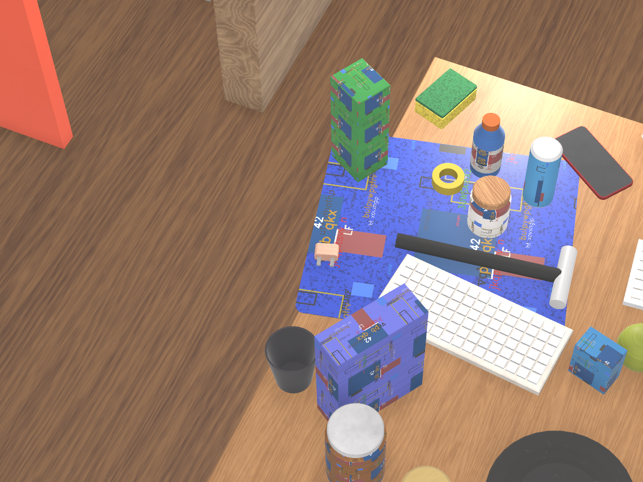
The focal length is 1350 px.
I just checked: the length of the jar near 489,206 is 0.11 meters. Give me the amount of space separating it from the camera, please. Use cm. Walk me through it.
True span = 11.0 cm (as stated)
Edge pixels: (485, 237), (493, 176)
Span in the image = sqrt((493 - 485)**2 + (237 - 176)**2) = 62 px
Distance = focal length * true span / span in the image = 1350 * 11.0 / 62 = 239.5 cm
